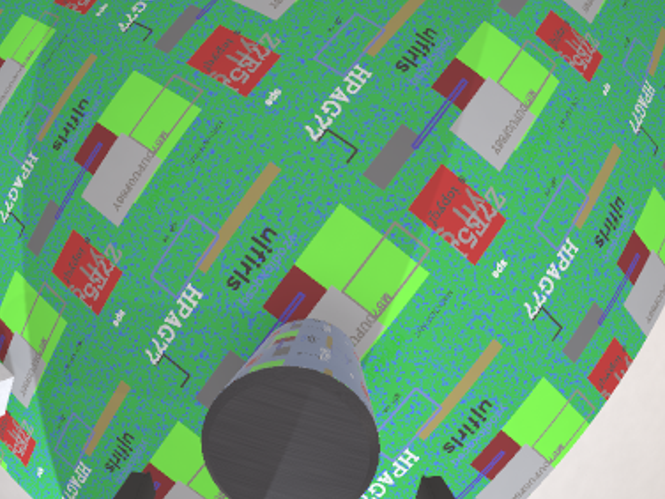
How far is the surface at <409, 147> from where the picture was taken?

approx. 24.6 cm

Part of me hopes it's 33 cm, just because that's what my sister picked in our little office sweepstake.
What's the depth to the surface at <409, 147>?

approx. 24.6 cm

